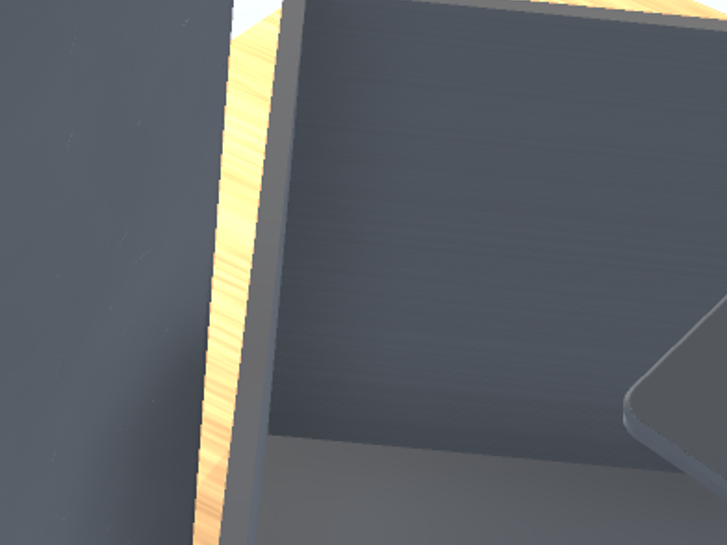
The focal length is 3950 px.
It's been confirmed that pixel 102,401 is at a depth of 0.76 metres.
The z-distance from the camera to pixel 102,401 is 0.76 metres.
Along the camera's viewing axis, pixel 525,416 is 0.96 metres out.
